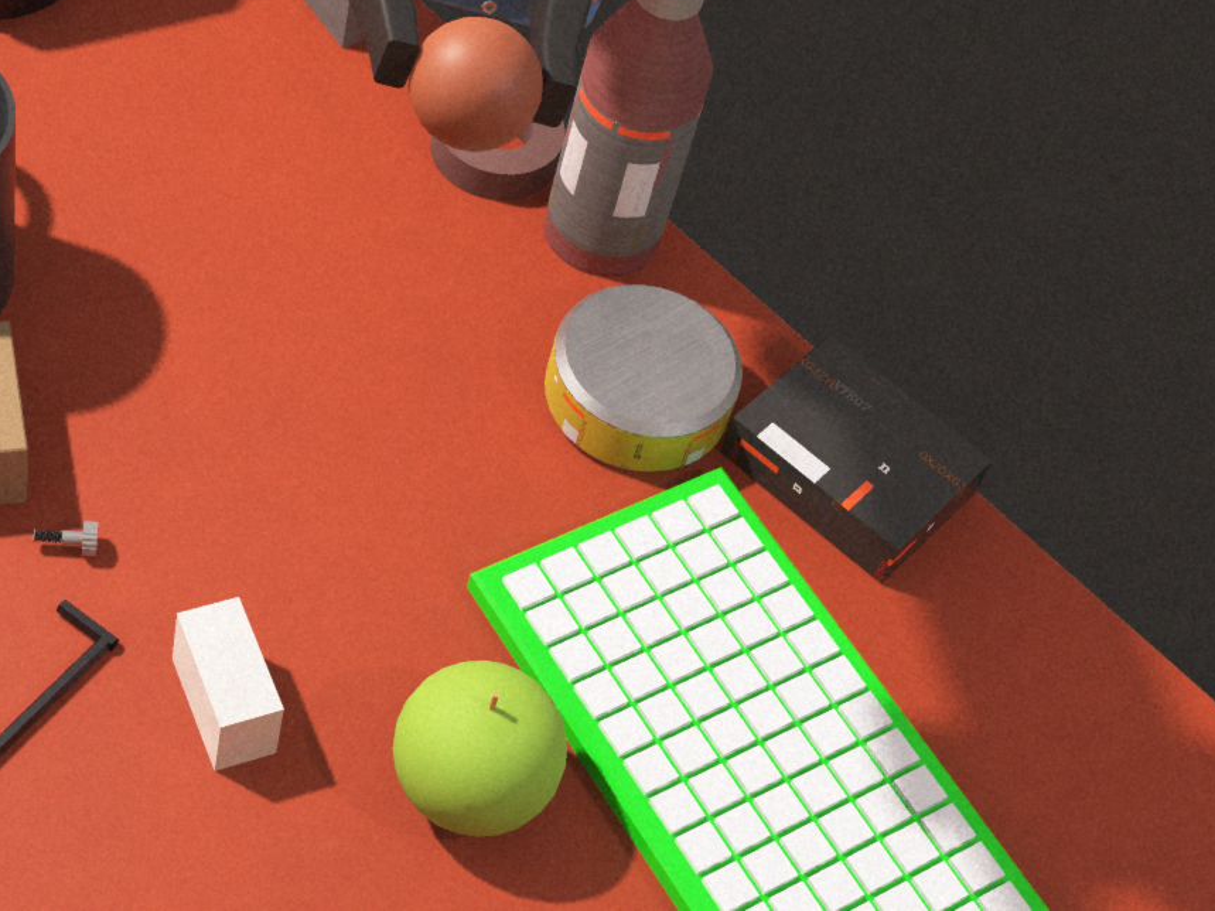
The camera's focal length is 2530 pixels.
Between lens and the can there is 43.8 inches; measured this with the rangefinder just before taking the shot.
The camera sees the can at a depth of 43.8 inches.
